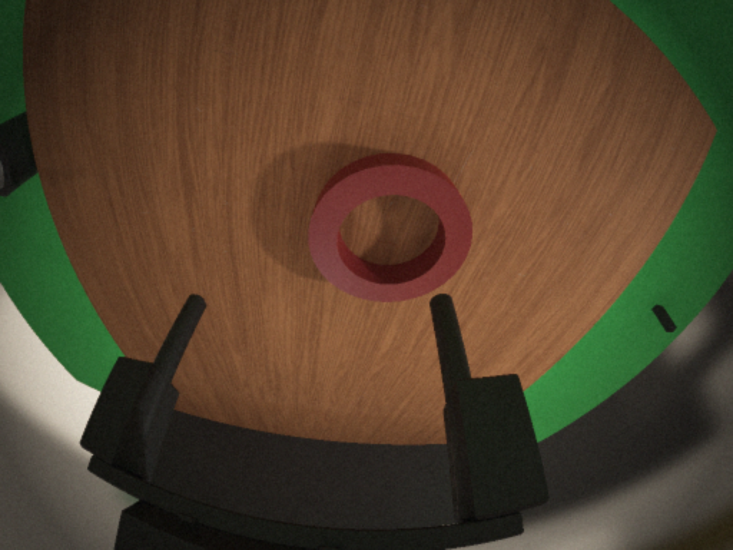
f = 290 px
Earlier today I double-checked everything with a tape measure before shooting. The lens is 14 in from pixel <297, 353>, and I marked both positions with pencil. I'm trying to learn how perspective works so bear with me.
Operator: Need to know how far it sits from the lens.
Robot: 14 in from the camera.
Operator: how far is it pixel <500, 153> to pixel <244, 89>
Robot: 7.4 in
